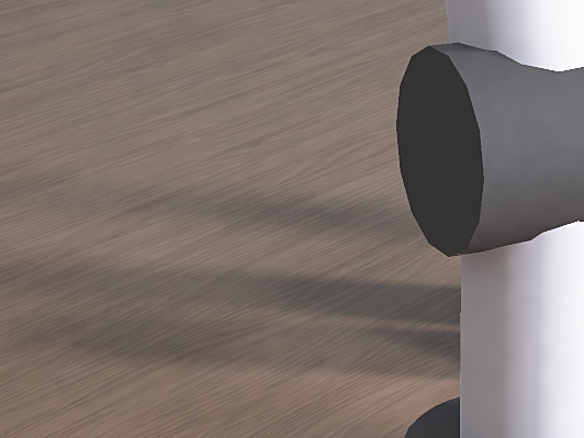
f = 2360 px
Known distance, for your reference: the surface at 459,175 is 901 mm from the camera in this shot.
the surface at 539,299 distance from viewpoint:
920 mm
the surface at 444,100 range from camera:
906 mm
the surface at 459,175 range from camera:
901 mm
